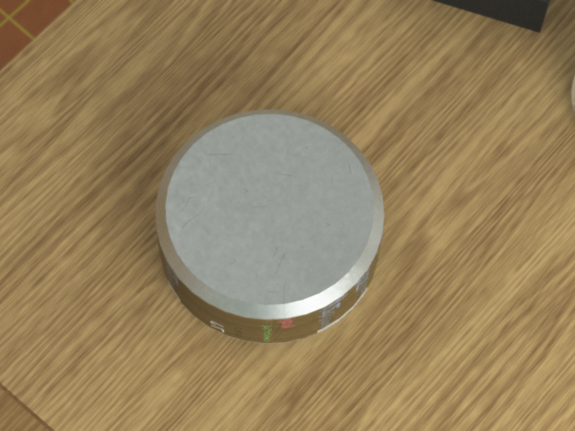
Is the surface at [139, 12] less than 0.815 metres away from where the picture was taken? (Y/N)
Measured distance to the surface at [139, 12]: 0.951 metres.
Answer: N.
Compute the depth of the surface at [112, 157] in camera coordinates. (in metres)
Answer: Depth: 0.916 metres.
